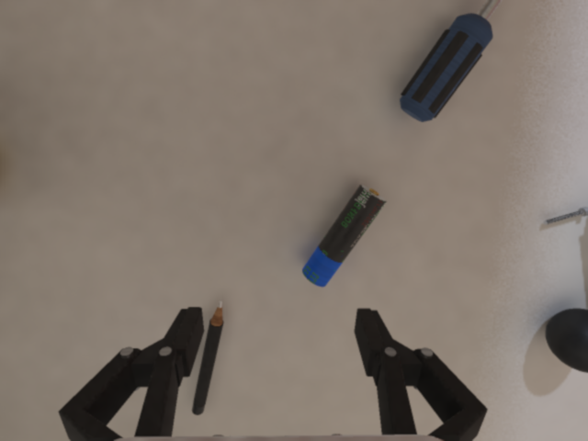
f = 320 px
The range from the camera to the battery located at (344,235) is 0.185 metres.
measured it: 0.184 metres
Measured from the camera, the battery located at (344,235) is 0.184 metres away.
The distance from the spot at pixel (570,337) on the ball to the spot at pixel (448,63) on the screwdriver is 0.199 metres.
